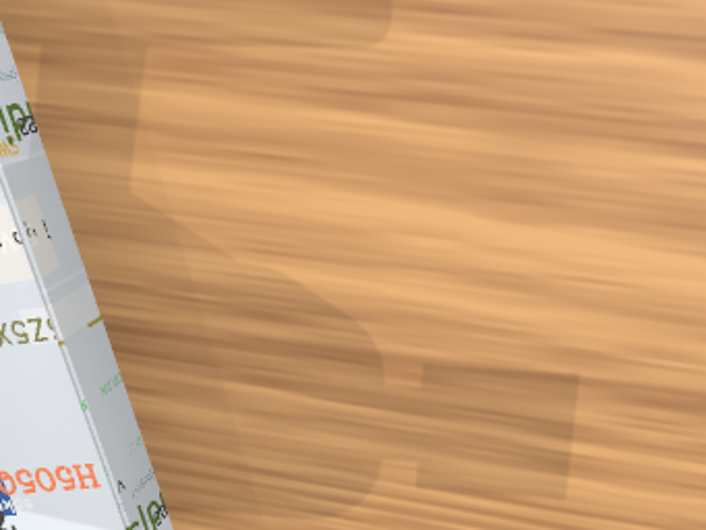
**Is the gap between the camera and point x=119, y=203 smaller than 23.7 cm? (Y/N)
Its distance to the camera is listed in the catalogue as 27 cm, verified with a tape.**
N

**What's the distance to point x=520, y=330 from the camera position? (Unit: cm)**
24.8 cm

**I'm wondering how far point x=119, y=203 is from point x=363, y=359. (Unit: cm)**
8.4 cm

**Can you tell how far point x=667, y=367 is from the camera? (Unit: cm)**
24 cm

